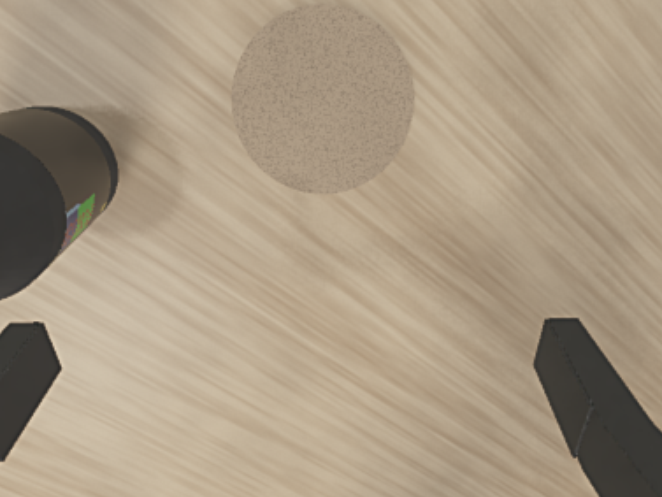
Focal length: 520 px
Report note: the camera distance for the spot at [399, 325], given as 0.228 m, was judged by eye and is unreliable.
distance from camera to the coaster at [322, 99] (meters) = 0.243
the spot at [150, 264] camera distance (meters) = 0.263
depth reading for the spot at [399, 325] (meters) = 0.295
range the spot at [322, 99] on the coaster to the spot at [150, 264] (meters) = 0.118
